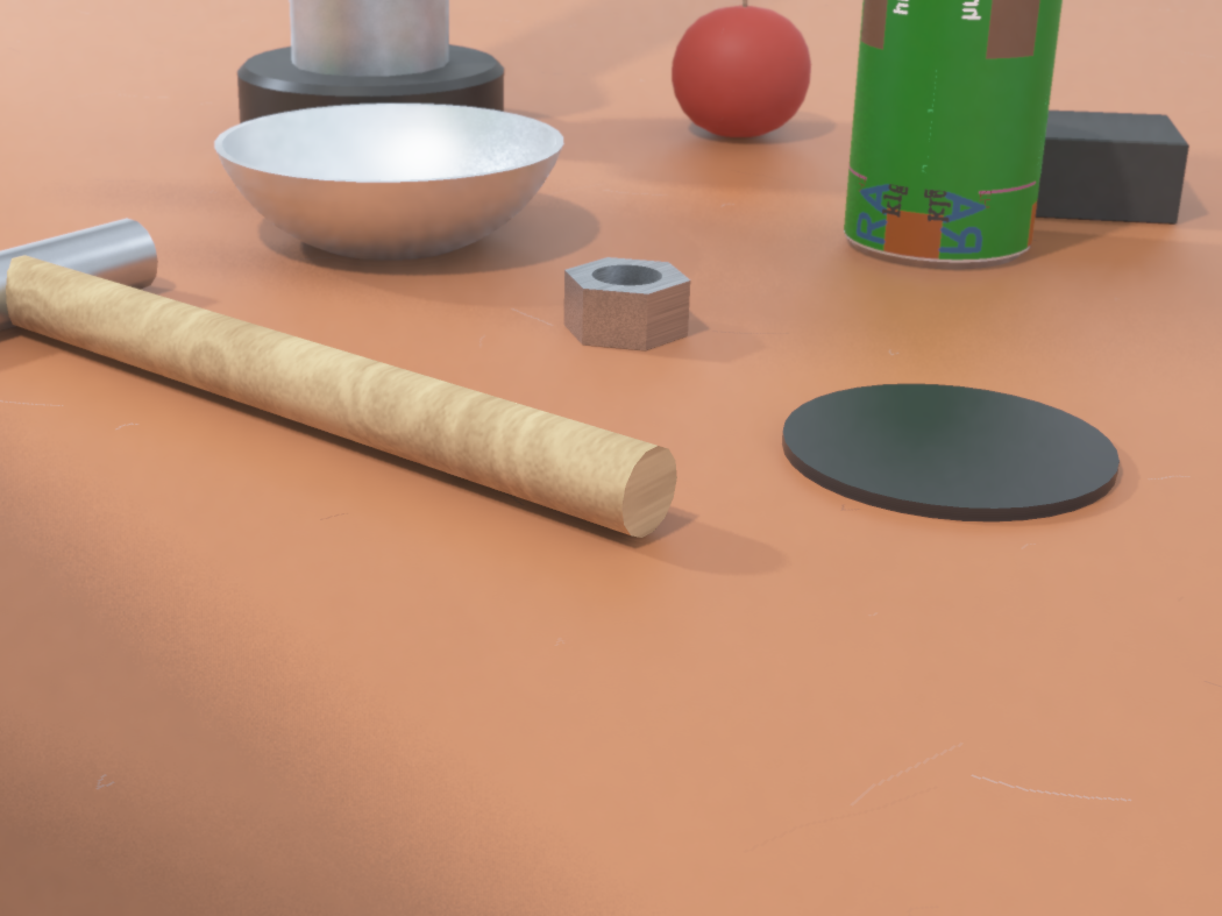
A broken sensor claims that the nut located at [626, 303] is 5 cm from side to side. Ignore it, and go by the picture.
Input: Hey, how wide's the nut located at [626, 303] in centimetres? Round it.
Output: 4
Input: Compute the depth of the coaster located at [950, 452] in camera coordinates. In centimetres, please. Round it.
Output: 51
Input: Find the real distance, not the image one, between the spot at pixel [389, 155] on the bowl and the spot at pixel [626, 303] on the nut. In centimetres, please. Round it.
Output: 21
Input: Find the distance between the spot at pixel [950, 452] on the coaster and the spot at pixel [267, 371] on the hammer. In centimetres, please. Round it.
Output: 20
